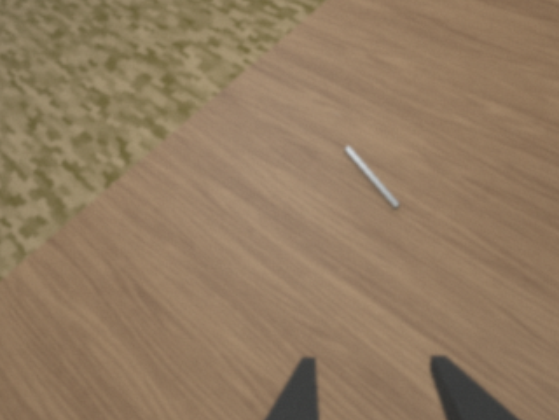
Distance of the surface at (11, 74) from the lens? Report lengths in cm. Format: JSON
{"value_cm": 191.3}
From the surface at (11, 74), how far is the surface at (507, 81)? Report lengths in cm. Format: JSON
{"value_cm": 196}
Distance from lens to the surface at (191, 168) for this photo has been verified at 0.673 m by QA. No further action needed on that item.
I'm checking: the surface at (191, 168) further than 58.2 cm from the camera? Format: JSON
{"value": true}
